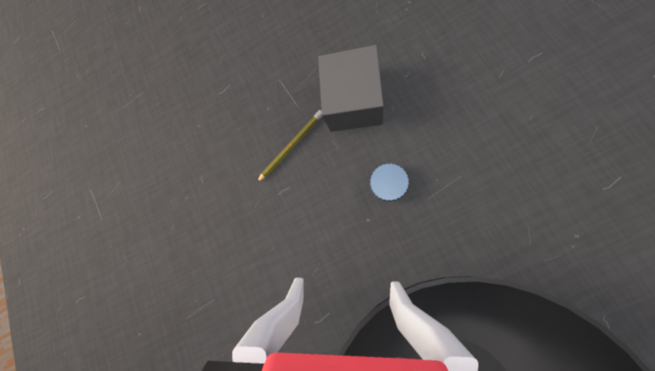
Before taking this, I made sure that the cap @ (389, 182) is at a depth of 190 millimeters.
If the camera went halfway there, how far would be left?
95 millimeters.
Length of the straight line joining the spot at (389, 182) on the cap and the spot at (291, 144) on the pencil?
88 millimeters.
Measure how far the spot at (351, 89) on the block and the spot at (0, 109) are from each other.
429 millimeters.
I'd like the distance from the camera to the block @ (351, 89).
184 millimeters.
